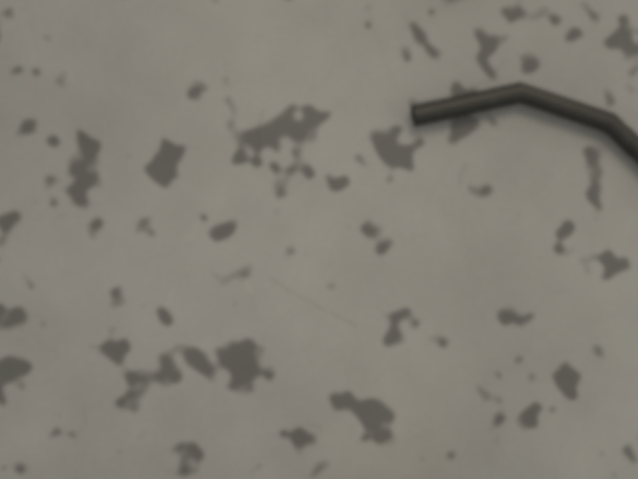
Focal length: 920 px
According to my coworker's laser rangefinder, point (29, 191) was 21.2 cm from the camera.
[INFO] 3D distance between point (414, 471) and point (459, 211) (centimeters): 6.1
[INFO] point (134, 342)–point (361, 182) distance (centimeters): 6.3
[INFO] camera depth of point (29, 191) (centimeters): 21.2
